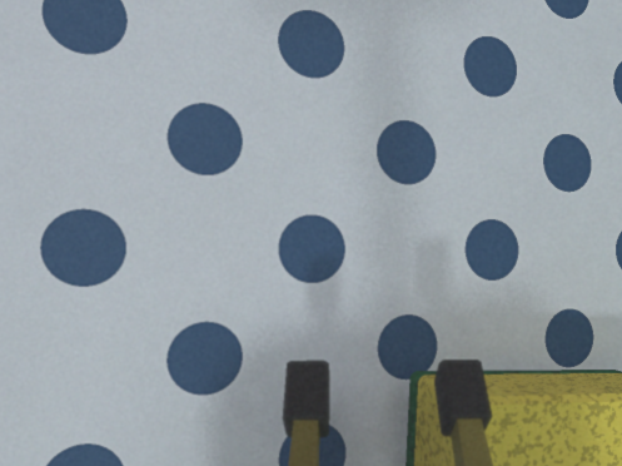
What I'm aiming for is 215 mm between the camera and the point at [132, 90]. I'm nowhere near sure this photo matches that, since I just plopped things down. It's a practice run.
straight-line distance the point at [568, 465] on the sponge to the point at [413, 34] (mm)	151
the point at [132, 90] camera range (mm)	160
